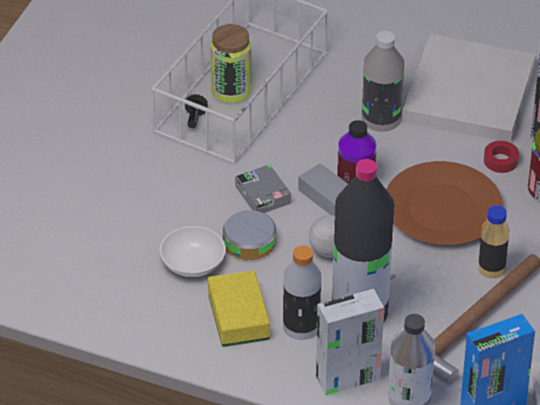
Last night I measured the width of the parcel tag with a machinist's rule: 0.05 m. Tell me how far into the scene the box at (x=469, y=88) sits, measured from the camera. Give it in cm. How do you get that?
Real size ≈ 18.7 cm
Edge pixels: (415, 77), (523, 98)
Size in the image = √((523 - 415)² + (98 - 77)²) = 110 px
Focal length ≈ 2460 px
Depth = focal length × real size / size in the image = 2460 × 18.7 / 110 = 418.2 cm
